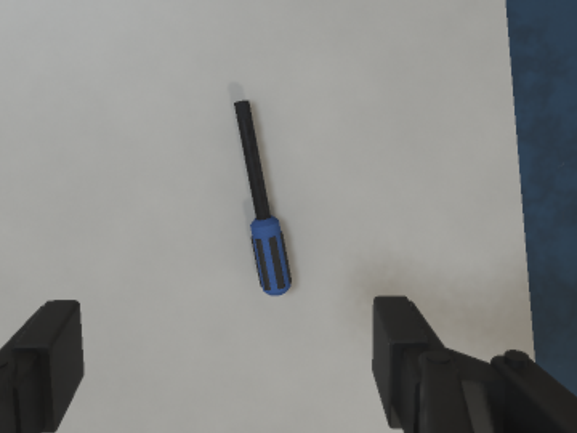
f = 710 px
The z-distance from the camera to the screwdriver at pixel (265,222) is 41 centimeters.
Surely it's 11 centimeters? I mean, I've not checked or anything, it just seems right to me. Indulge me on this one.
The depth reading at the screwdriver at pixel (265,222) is 41 centimeters.
